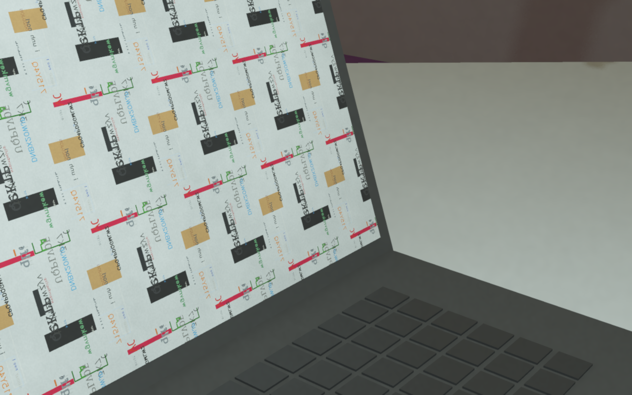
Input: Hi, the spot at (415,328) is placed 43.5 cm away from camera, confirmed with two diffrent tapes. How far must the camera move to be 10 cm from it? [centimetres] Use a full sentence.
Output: Going by the figure you gave, it's 33.5 cm.
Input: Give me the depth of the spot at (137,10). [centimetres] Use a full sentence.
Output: Measured from the camera, the spot at (137,10) is 39.8 cm away.
